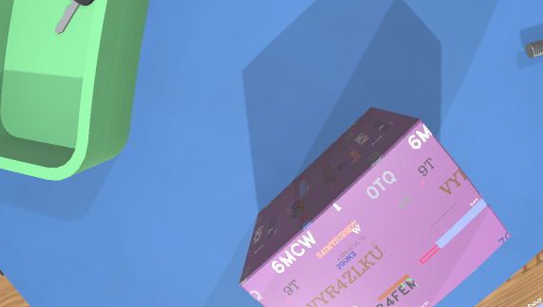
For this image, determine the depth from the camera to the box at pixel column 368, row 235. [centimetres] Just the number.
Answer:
14.8
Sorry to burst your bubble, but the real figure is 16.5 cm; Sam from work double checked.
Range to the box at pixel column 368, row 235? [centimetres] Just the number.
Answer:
16.5
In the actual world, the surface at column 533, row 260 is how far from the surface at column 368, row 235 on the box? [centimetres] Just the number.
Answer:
21.2
